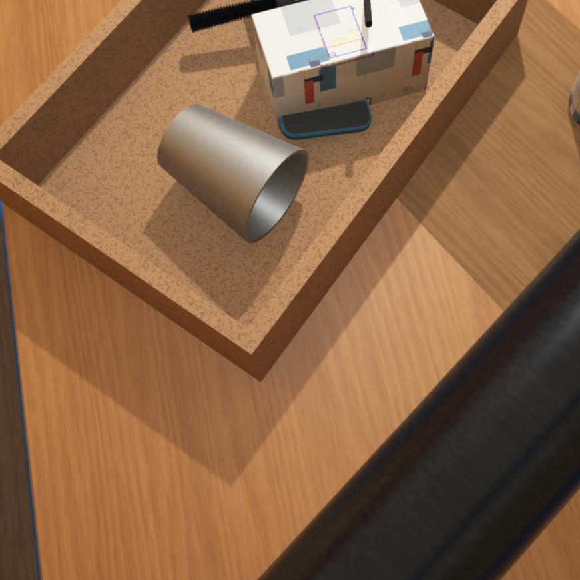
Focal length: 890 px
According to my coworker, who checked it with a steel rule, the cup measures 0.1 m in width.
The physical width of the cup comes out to 0.1 m.
